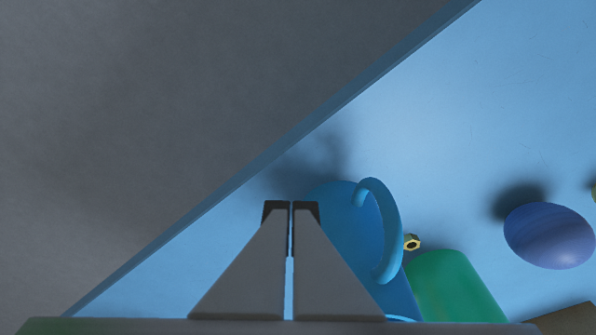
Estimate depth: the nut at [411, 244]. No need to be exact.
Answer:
approx. 10 inches
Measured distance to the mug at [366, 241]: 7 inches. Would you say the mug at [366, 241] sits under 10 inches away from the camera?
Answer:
yes
